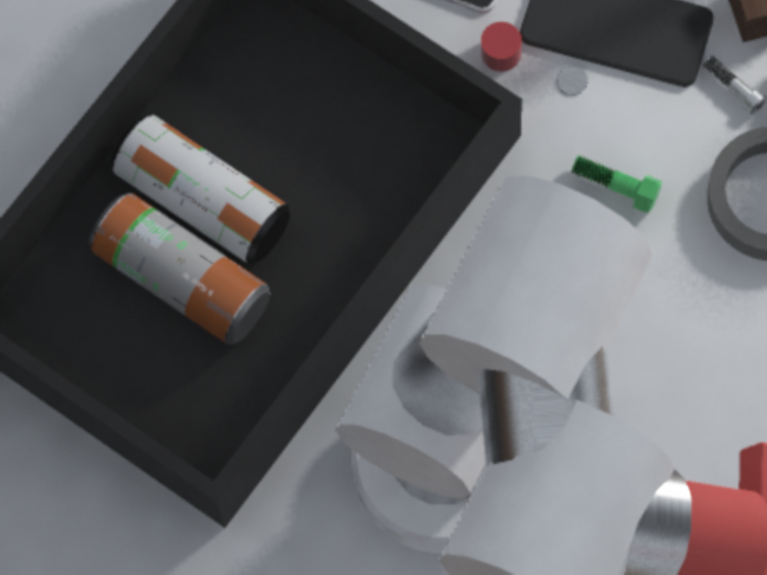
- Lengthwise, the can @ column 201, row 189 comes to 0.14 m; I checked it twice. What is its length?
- 0.14 m.
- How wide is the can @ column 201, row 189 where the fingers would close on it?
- 0.05 m wide.
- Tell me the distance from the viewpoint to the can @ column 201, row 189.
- 2.45 m from the camera.
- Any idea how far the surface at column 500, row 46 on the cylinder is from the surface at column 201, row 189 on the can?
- It comes to 0.26 m.
